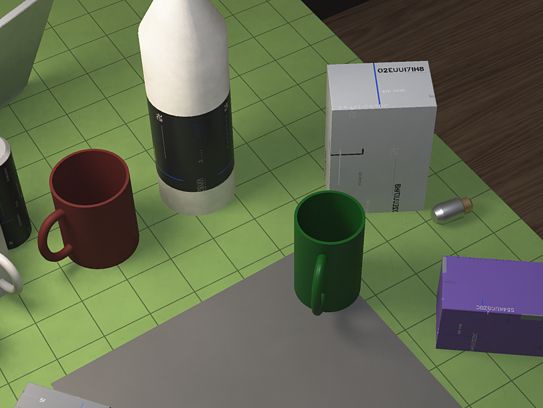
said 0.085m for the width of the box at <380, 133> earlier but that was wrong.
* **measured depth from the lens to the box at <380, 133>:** 1.187m.
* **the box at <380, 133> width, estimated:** 0.113m.
